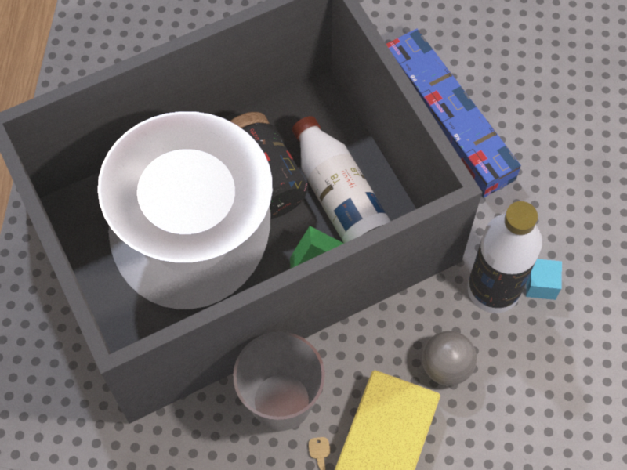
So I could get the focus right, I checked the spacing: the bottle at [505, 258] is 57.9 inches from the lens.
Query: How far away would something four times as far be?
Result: 231.6 inches
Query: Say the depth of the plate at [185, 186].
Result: 60.7 inches
